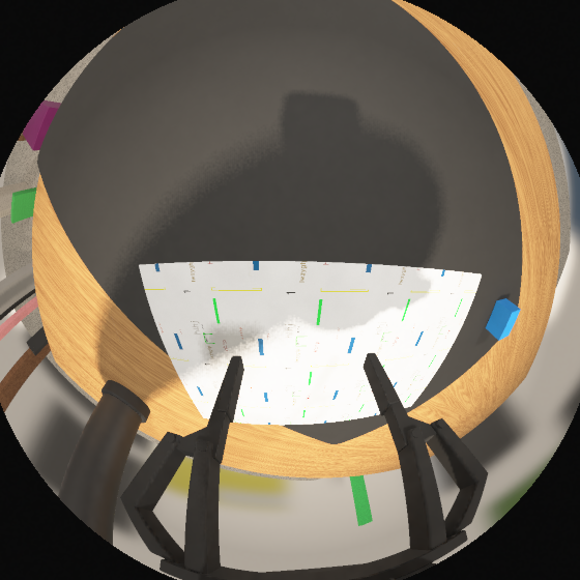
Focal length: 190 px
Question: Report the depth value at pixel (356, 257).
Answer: around 11.4 centimetres

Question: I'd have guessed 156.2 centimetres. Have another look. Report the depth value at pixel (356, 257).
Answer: around 11.4 centimetres

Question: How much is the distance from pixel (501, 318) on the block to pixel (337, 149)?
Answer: around 25.4 centimetres

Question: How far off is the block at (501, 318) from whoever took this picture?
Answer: around 12.8 centimetres

